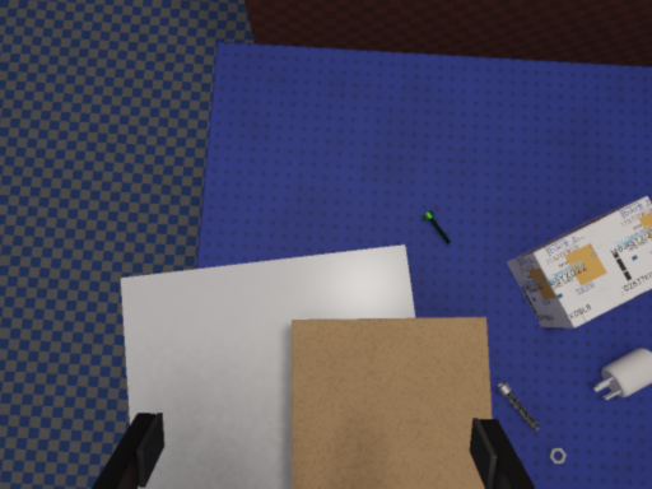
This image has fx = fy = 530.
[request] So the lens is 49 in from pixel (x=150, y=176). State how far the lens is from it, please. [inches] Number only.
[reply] 49
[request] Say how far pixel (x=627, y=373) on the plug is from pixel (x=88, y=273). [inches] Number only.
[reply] 43.3
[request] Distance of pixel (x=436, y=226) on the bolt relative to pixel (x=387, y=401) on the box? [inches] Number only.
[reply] 7
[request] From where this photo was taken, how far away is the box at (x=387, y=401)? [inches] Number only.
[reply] 15.9
